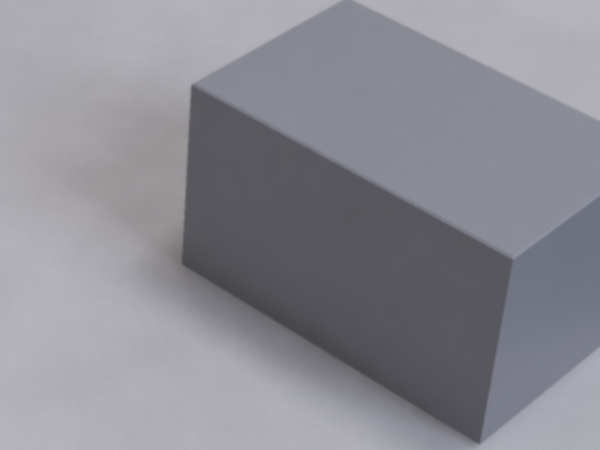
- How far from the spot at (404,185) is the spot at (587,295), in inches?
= 2
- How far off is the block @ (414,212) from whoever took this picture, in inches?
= 16.2
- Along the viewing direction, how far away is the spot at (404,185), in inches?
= 16.3
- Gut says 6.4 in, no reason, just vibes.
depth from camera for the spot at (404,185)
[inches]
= 16.3
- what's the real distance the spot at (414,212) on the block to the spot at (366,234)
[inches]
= 0.6
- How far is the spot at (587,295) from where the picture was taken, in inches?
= 17.2
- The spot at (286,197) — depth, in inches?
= 17.1
